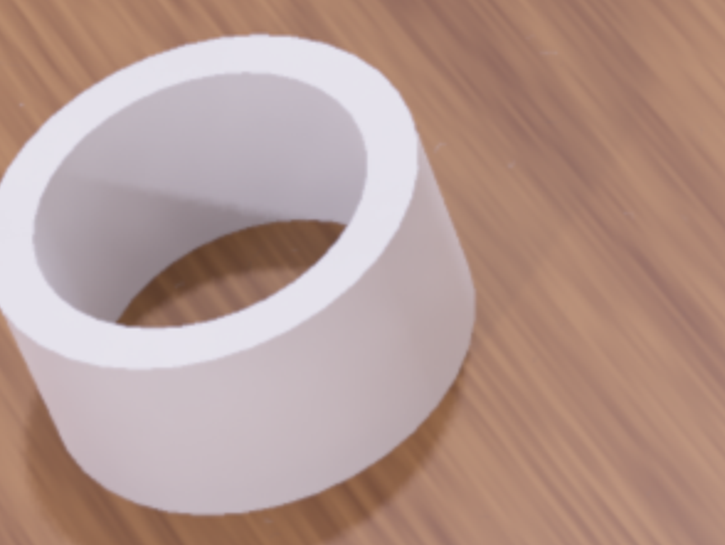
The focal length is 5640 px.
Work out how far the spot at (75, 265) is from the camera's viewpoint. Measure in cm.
125 cm.

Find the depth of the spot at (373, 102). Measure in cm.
123 cm.

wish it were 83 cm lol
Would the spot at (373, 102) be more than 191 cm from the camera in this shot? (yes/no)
No.

